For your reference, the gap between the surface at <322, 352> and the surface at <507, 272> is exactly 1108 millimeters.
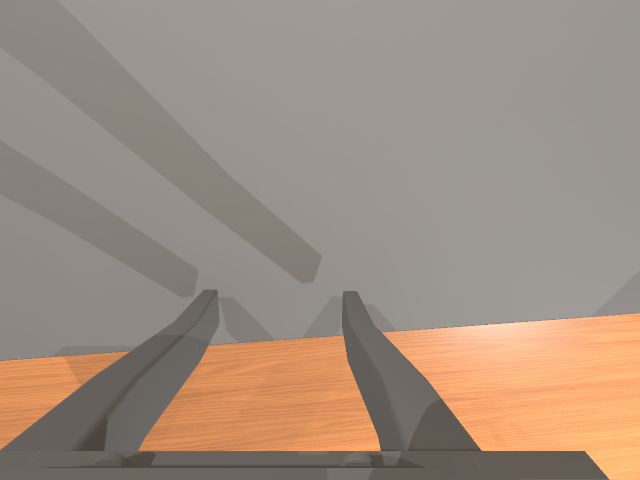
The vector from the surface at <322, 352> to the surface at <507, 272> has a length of 1108 millimeters.
